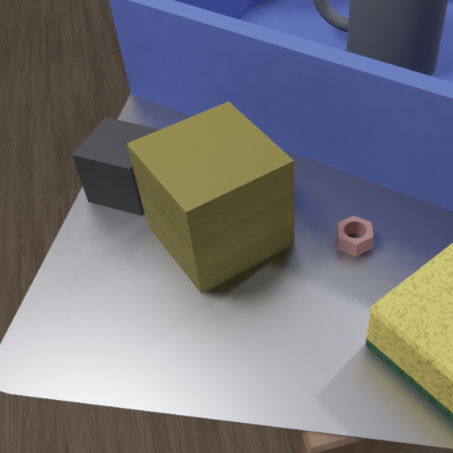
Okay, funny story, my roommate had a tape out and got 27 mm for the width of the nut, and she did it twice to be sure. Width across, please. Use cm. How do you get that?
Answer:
Real size = 2.7 cm (as stated)
Answer: 2.7 cm
